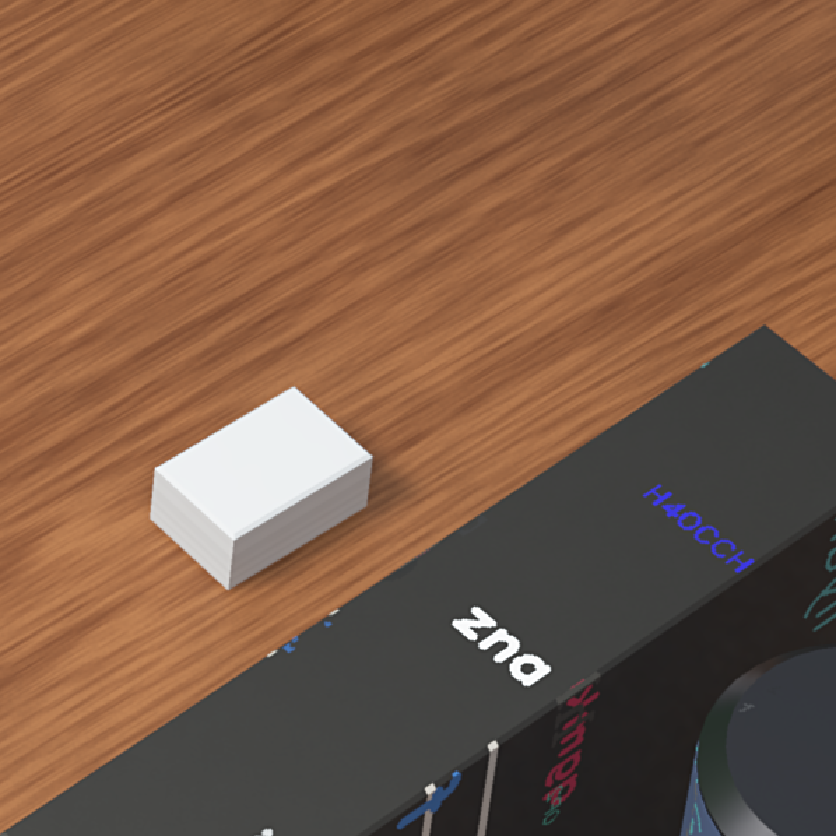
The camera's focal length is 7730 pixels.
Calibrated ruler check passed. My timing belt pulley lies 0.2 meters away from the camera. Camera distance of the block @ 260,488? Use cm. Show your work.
True size: about 3.6 cm
Edges: (173, 540), (347, 435)
Size in pixels = sqrt((347 - 173)^2 + (540 - 435)^2) = 203 px
Depth = focal length * true size / size in pixels = 7730 * 3.6 / 203 = 137.1 cm
